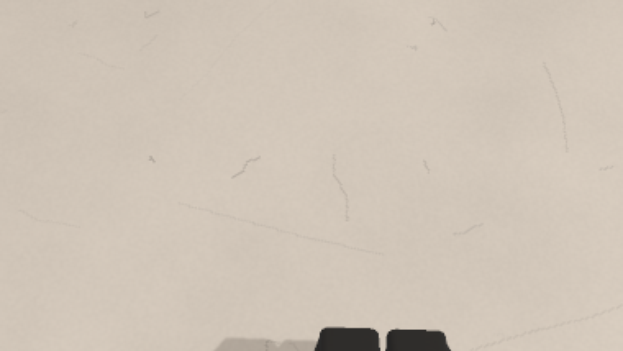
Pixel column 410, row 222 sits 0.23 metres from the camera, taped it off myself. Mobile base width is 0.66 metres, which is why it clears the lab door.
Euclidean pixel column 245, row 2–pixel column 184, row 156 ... 0.05 metres
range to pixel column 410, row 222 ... 0.23 metres
